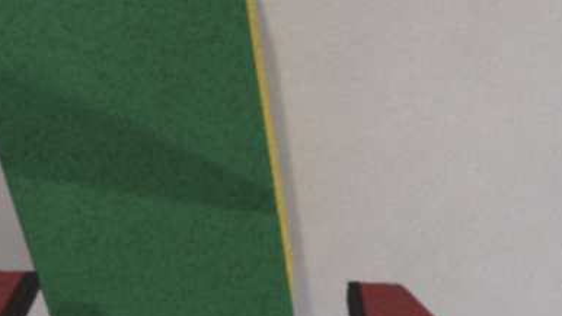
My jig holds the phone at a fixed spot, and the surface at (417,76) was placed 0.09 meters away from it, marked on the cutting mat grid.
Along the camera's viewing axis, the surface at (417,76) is 0.09 meters out.
